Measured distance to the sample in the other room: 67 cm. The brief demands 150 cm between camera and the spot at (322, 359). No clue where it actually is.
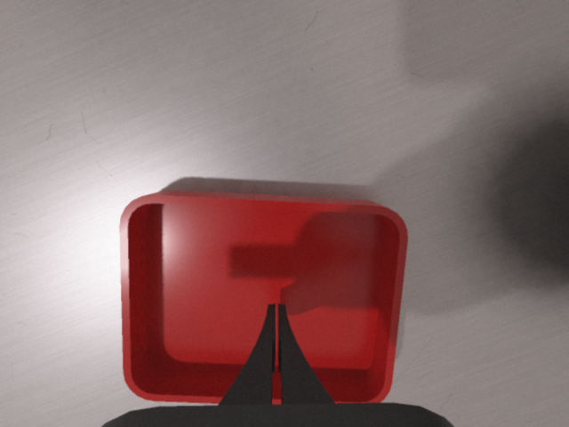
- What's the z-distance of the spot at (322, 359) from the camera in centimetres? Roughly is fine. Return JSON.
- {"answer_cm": 15}
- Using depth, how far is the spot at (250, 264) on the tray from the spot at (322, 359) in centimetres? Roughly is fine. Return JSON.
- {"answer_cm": 5}
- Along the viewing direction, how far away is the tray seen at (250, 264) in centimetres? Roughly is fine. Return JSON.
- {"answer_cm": 14}
